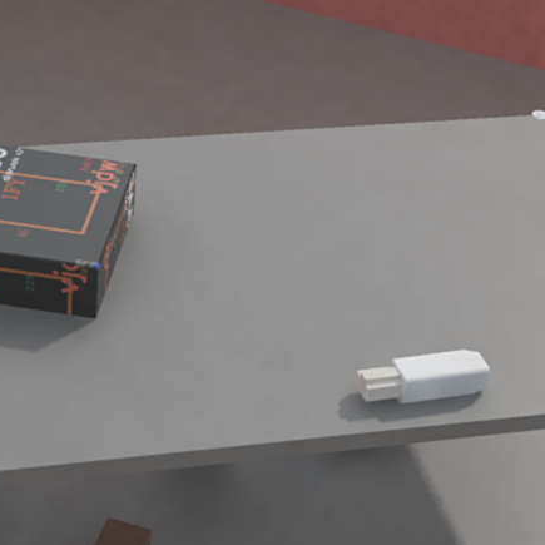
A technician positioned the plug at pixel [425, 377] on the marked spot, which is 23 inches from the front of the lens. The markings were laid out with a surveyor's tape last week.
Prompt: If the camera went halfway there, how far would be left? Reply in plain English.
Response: That comes to 11.5 inches.

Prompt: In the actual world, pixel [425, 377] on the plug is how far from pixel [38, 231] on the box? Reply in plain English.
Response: Going straight from pixel [425, 377] on the plug to pixel [38, 231] on the box covers 6.9 inches.

